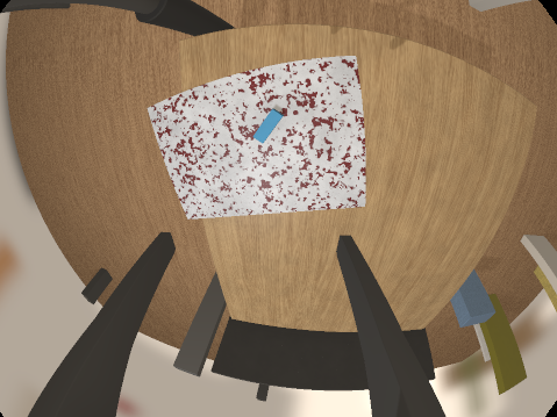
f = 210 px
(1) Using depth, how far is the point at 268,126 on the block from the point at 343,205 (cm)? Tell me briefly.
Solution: approx 21.8 centimetres
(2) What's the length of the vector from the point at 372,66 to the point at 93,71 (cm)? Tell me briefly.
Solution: Approximately 177 centimetres.
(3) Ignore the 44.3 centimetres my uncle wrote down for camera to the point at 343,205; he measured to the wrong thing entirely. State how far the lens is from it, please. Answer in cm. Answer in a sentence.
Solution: It's 42.3 centimetres away.
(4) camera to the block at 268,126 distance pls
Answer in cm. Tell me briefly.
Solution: Depth: 34.7 centimetres.
